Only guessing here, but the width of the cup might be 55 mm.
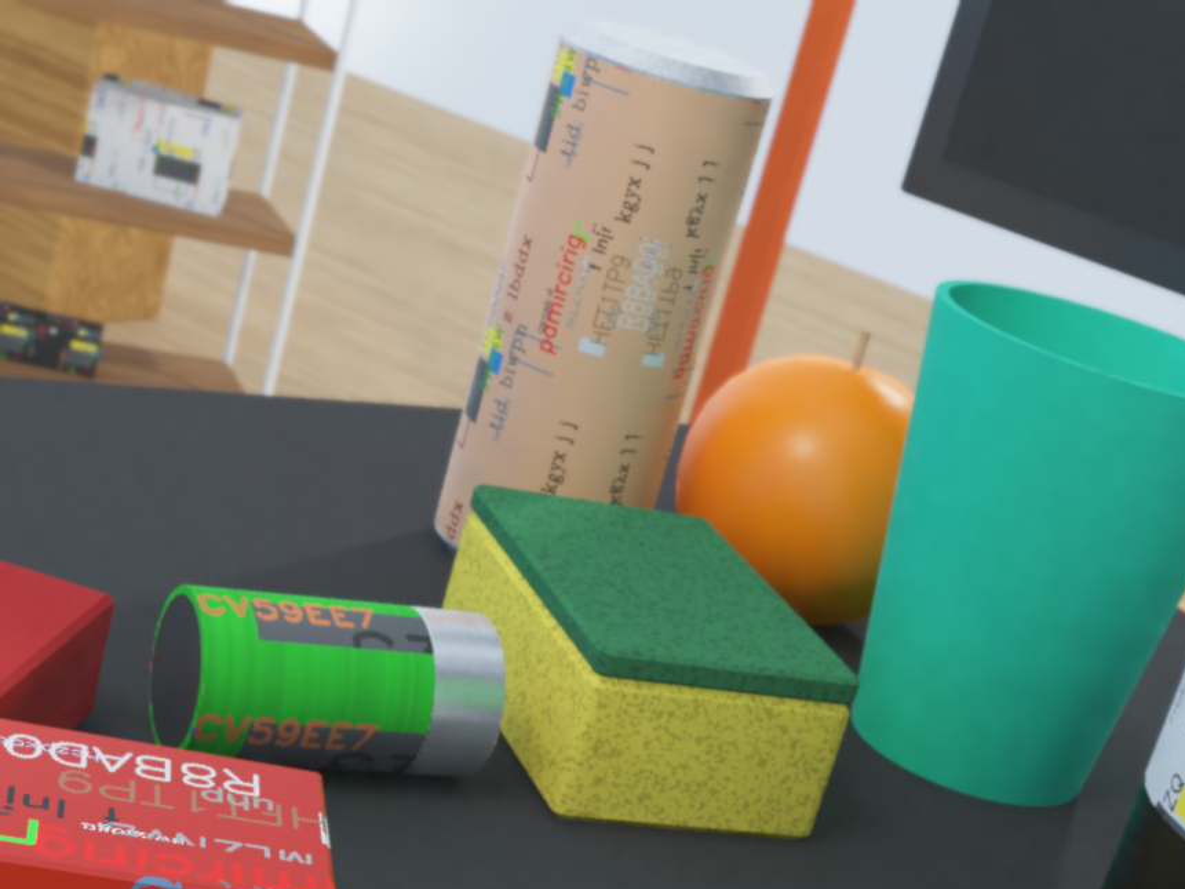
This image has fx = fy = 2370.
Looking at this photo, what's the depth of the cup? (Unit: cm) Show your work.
Physical span: about 6.9 cm
Endpoints: (893, 504), (1180, 600)
Span in the image = sqrt((1180 - 893)^2 + (600 - 504)^2) = 303 px
Depth = focal length * physical span / span in the image = 2370 * 6.9 / 303 = 54.0 cm
